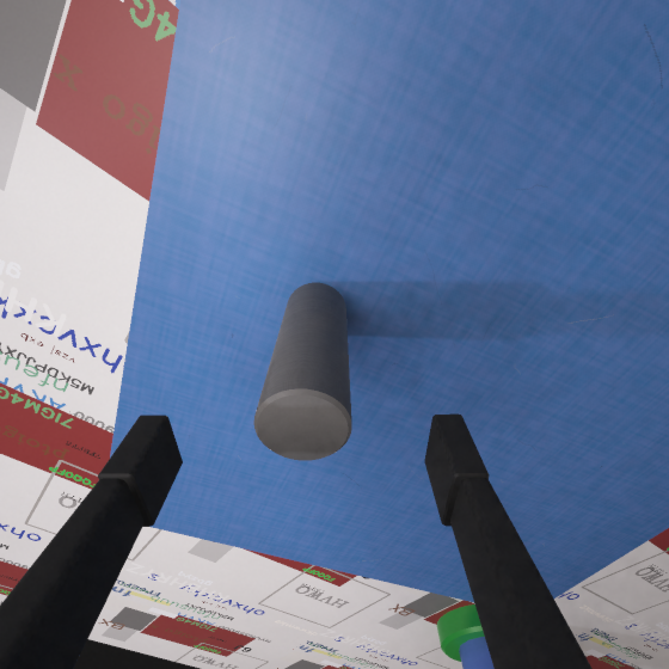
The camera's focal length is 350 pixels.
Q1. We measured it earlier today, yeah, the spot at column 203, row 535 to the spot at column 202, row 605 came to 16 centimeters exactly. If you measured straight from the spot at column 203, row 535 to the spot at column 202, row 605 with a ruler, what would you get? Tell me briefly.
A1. 16 centimeters

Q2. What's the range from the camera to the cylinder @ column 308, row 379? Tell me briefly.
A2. The depth is 13.3 centimeters.

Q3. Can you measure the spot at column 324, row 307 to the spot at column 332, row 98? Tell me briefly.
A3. Straight line: 10.2 centimeters.

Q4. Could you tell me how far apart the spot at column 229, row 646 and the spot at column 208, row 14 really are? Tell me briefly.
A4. 70.4 centimeters

